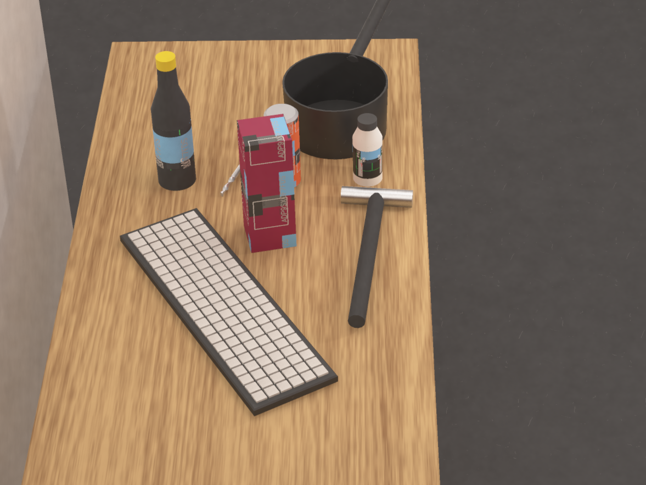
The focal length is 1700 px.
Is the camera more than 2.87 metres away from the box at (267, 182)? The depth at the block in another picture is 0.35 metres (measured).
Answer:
Nope.
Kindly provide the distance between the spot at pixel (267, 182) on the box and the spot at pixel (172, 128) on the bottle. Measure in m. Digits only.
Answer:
0.21
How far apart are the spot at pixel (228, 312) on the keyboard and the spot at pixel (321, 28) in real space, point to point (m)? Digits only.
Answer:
2.12
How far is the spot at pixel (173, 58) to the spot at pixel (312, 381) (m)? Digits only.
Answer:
0.56
